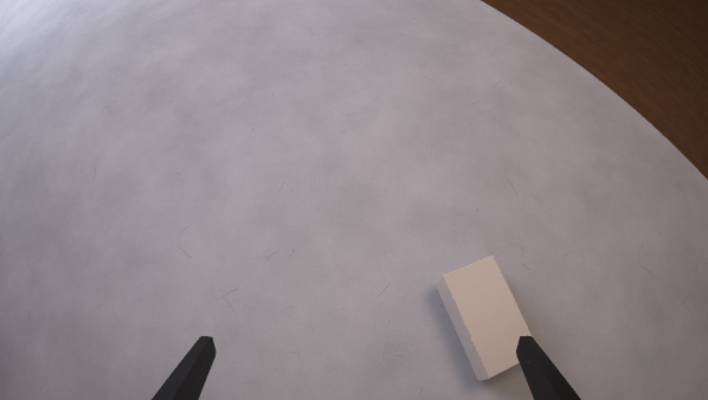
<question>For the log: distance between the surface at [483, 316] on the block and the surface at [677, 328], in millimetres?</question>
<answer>141</answer>
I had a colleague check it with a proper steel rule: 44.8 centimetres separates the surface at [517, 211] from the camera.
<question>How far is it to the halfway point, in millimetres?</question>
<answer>224</answer>
